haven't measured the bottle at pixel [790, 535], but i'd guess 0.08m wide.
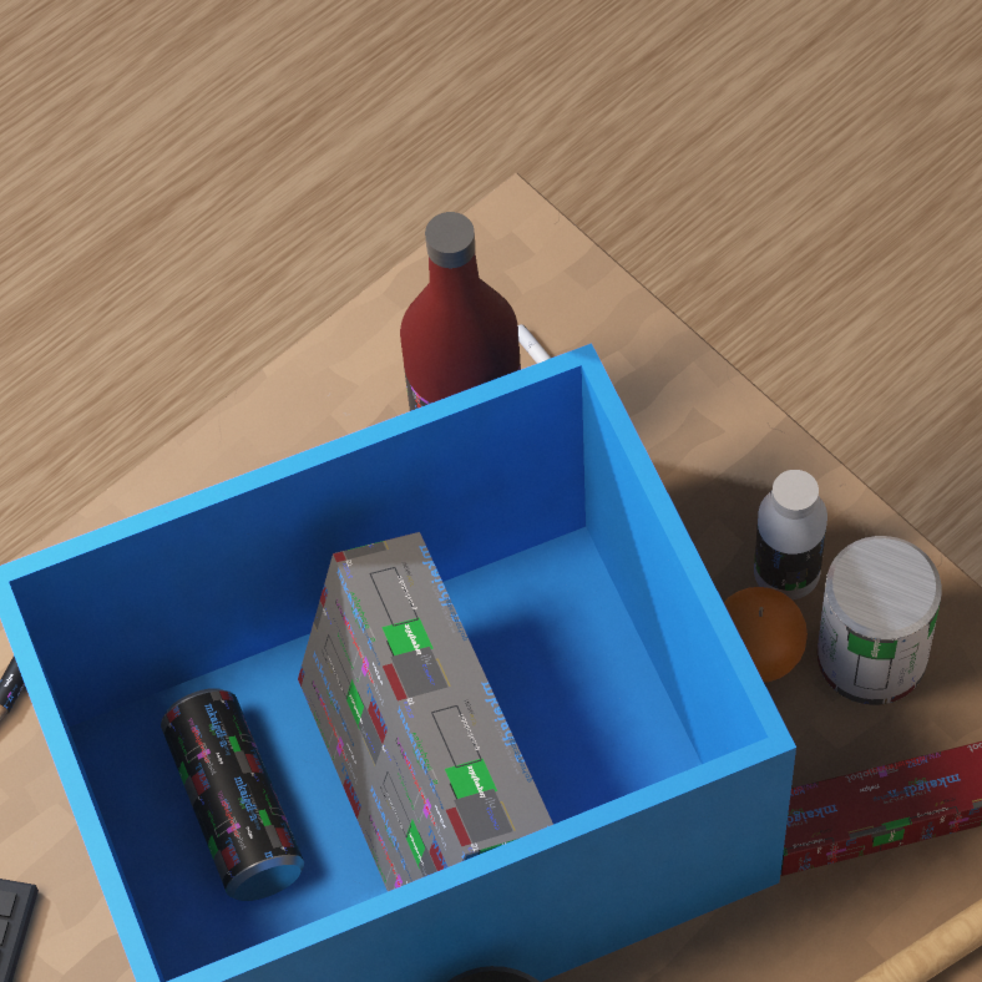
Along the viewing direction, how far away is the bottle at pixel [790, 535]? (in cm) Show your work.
True size ≈ 4.5 cm
Edge pixels: (756, 530), (824, 537)
Apparent size = sqrt((824 - 756)^2 + (537 - 530)^2) = 68 px
Focal length ≈ 2970 px
Distance = focal length * true size / apparent size = 2970 * 4.5 / 68 = 196.5 cm
